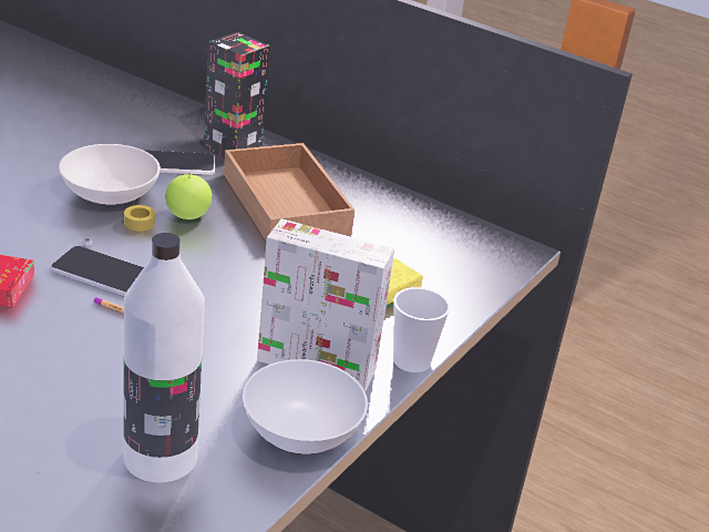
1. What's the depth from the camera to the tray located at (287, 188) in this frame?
195 cm
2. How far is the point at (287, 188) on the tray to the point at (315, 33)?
33 cm
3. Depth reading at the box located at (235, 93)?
195 cm
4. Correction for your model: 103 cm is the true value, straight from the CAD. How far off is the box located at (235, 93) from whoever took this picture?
103 cm
